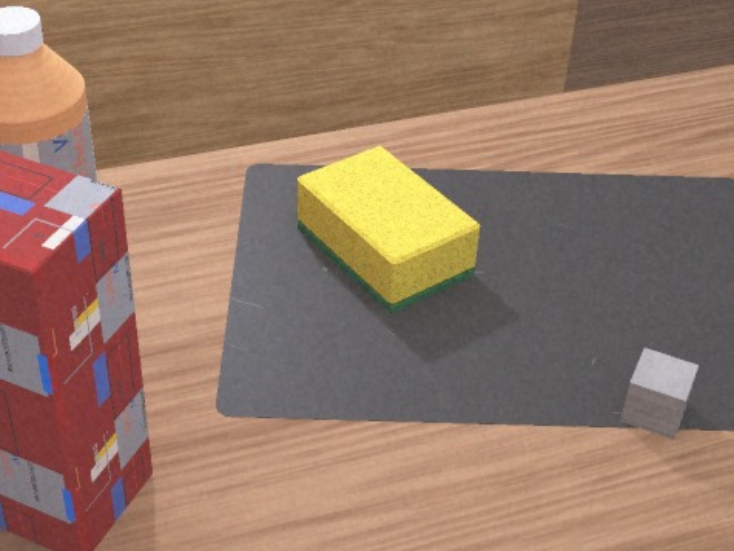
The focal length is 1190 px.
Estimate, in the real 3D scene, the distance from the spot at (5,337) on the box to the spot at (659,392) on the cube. They're about 0.31 m apart.
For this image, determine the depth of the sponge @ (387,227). Around 0.656 m.
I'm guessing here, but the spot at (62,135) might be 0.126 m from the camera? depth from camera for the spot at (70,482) Its depth is about 0.491 m.
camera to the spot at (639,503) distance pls The camera is 0.565 m from the spot at (639,503).
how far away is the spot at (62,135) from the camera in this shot Depth: 0.637 m.
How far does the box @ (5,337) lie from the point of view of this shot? About 0.447 m.
